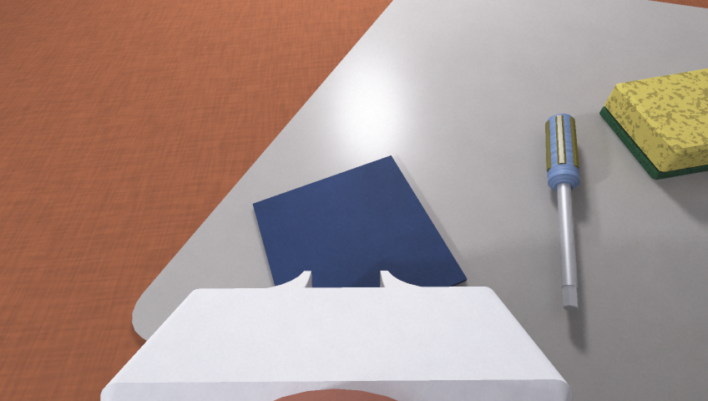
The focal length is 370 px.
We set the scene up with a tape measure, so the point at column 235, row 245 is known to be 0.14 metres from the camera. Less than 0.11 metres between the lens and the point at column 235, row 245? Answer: no
